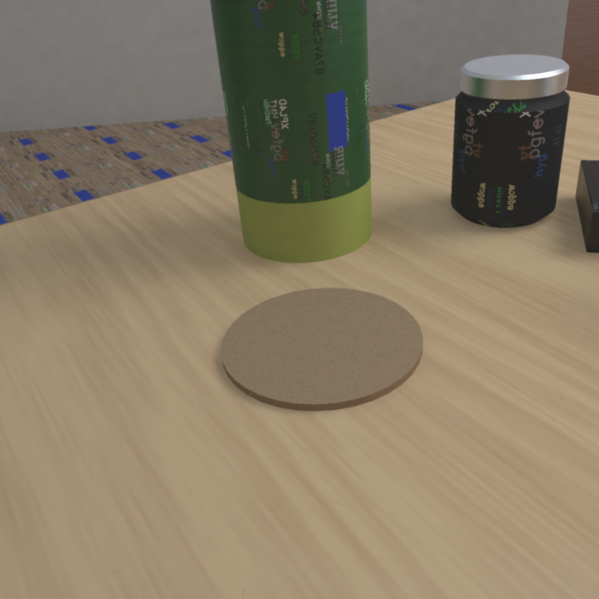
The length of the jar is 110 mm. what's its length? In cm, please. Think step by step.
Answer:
Real size = 11.0 cm (as stated)
No estimate is needed, so the answer is 11.0 cm.
